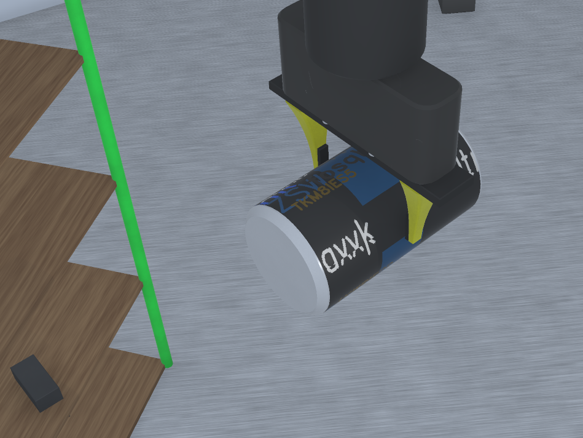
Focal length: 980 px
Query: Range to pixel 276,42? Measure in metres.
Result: 2.172 metres.
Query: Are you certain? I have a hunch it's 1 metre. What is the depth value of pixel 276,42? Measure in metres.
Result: 2.172 metres.
